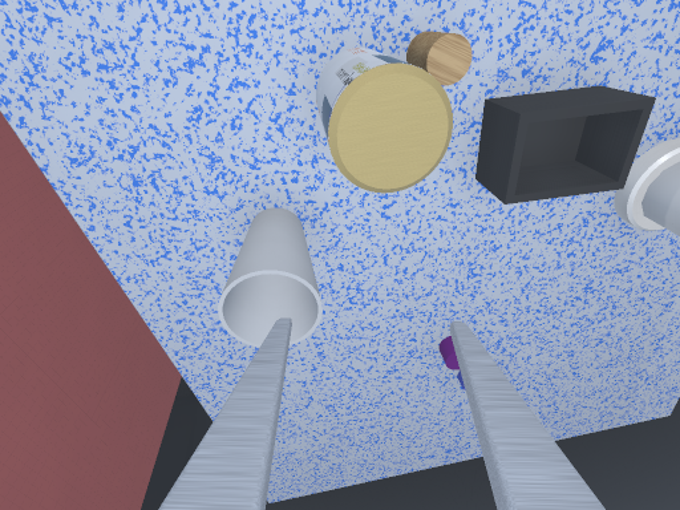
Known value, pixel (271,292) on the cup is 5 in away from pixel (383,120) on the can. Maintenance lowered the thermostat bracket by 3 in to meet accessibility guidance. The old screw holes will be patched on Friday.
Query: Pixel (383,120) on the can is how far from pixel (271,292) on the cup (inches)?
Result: 5 in.
